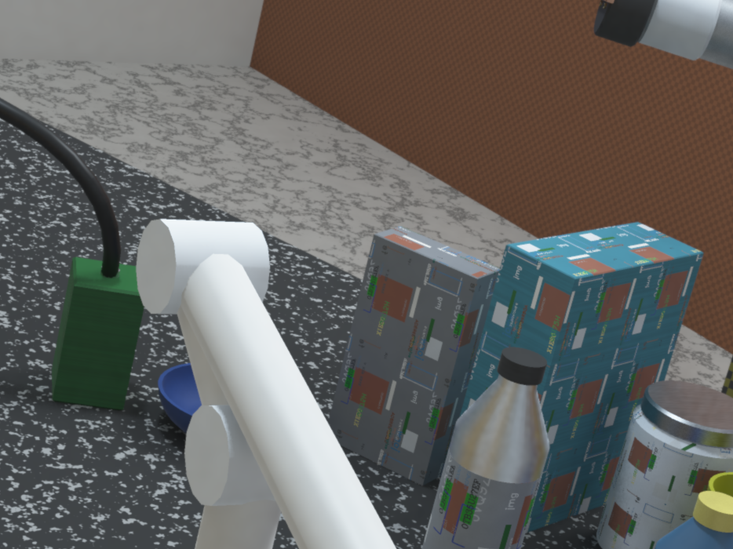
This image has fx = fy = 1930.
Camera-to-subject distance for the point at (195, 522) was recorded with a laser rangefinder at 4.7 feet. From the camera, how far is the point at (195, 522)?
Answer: I'll go with the given 4.7 feet.
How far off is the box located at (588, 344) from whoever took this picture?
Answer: 4.9 feet from the camera.
